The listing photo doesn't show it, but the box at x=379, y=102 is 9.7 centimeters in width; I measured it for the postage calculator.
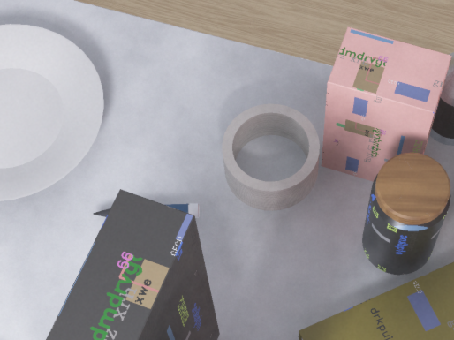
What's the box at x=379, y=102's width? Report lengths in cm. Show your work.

Actual size ≈ 9.7 cm (as stated)
There's nothing to calculate: the width is 9.7 cm.
